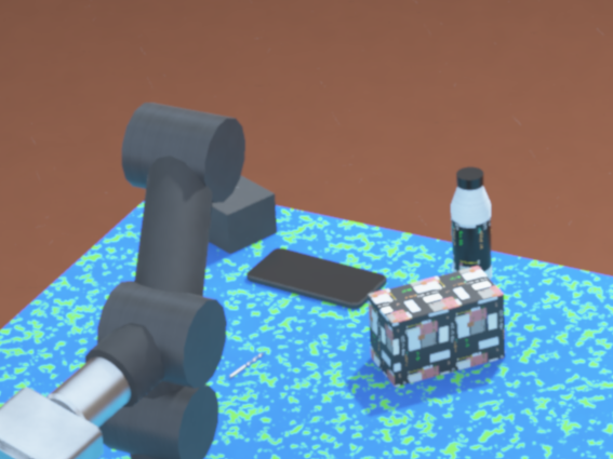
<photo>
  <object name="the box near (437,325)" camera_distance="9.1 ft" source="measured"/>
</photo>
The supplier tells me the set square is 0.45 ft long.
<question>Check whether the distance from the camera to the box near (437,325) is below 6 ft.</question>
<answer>No</answer>
